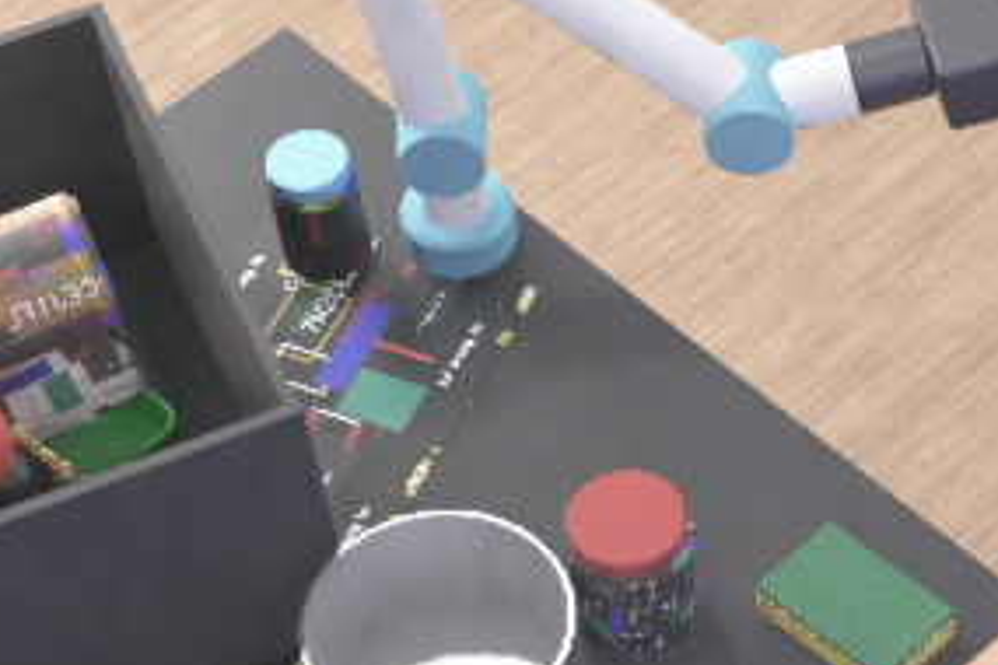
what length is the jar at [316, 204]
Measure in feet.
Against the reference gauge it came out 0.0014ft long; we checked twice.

Roughly 0.3ft. The 0.0014ft figure must have the wrong number or unit.

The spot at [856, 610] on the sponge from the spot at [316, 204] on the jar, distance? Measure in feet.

Approximately 1.6ft.

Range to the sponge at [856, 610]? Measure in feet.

Approximately 6.9ft.

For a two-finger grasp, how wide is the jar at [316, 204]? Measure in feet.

Approximately 0.2ft.

